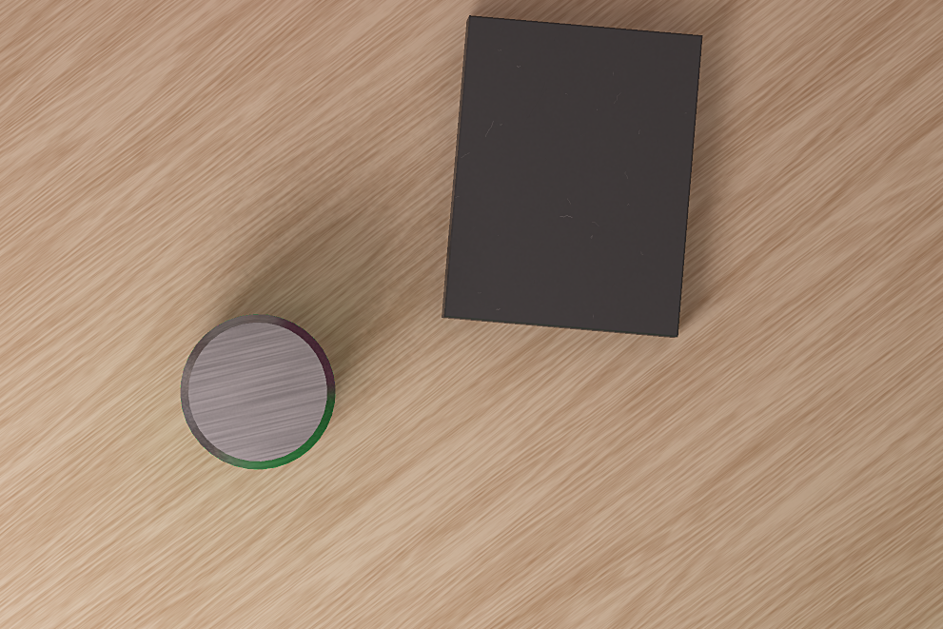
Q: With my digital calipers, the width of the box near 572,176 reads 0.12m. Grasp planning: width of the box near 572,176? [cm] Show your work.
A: Actual size: about 12.0 cm (given)
So the width is 12.0 cm.
